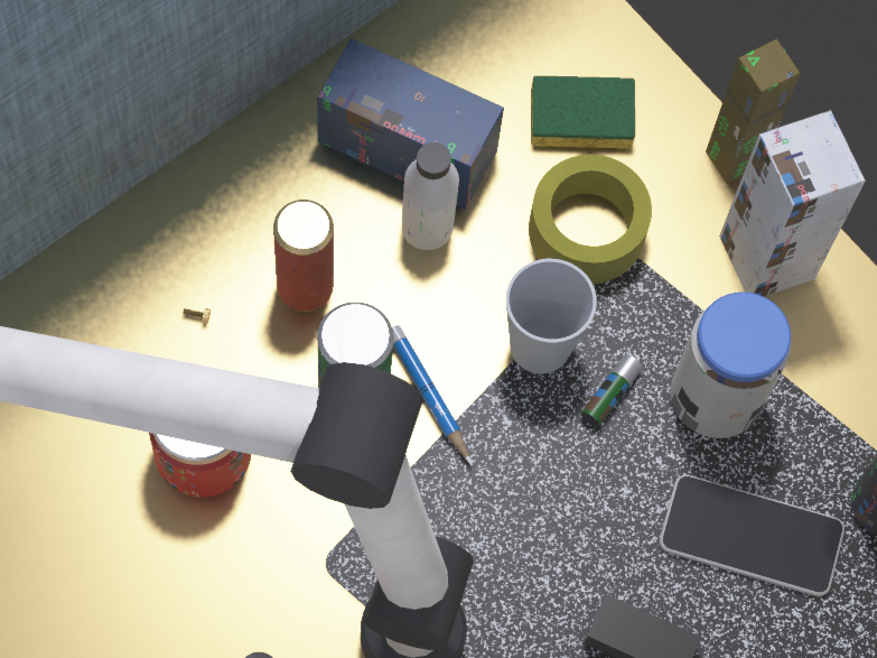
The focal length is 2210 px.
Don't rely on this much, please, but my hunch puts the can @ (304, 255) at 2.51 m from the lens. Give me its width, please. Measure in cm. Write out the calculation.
Distance ≈ 194.1 cm
Edge pixels: (274, 255), (333, 255)
Apparent size = 333 - 274 = 59 px
Real size = distance × apparent size / focal length = 194.1 × 59 / 2210 = 5.2 cm
